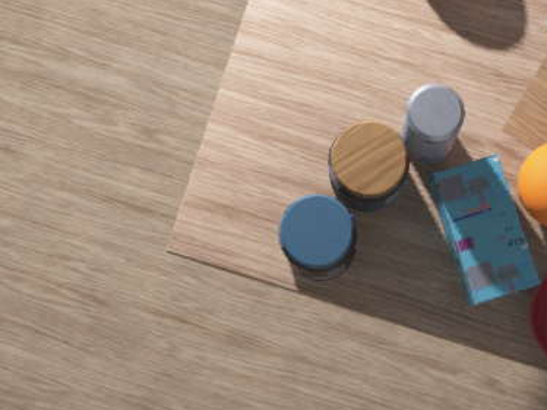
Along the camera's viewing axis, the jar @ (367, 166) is 1.138 m out.
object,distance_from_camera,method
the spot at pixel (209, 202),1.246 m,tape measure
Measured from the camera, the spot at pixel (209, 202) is 1.246 m away.
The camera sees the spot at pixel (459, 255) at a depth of 1.158 m.
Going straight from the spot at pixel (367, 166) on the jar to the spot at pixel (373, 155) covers 0.011 m.
